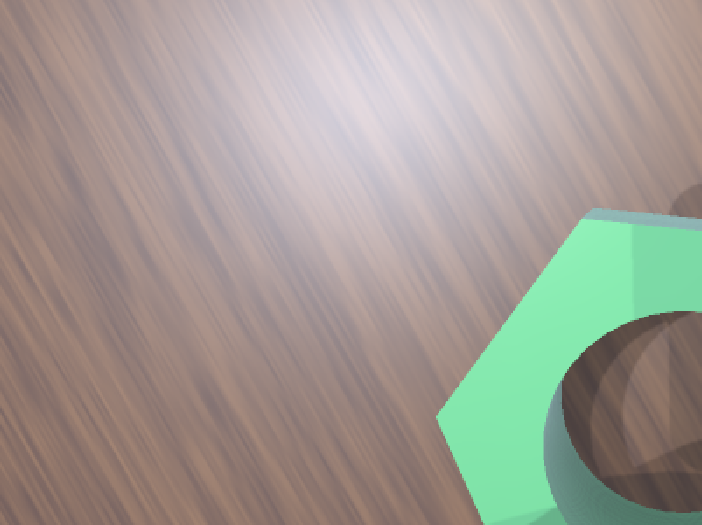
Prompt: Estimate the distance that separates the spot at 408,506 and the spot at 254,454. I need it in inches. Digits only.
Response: 0.7

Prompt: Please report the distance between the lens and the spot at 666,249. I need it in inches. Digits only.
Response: 3.5

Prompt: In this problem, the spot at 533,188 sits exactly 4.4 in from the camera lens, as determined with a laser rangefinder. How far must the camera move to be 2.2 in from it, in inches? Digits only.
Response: 2.2

